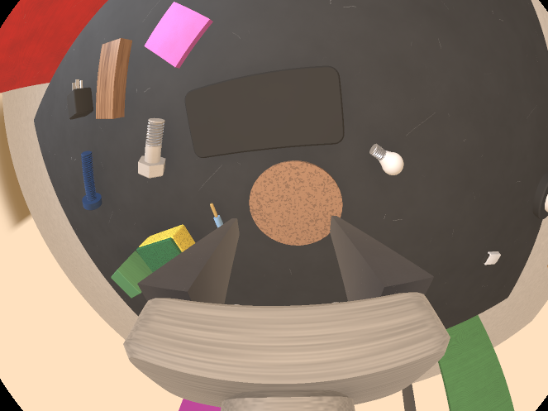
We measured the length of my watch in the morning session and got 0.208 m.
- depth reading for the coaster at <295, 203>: 0.215 m
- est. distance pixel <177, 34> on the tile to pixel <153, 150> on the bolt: 0.131 m
